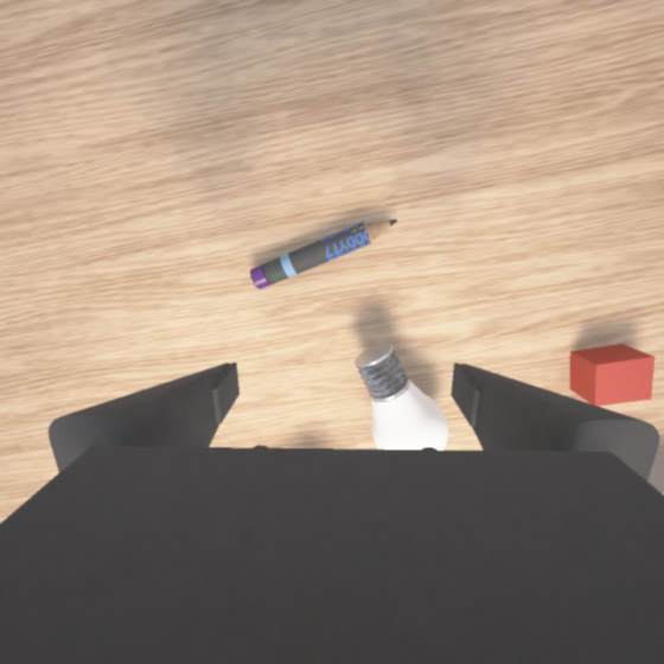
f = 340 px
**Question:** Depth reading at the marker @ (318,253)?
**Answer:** 7.7 inches

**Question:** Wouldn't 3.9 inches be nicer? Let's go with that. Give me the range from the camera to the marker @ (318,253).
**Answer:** 7.7 inches

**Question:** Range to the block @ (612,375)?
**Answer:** 7.8 inches

